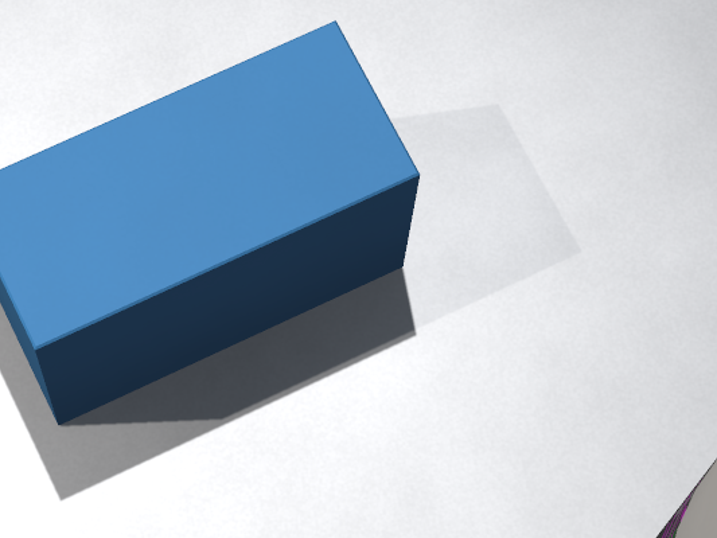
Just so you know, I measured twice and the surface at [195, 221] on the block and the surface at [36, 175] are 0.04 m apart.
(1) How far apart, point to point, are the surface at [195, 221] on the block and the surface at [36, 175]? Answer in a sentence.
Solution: As the crow flies, the surface at [195, 221] on the block to the surface at [36, 175] is 0.04 m.
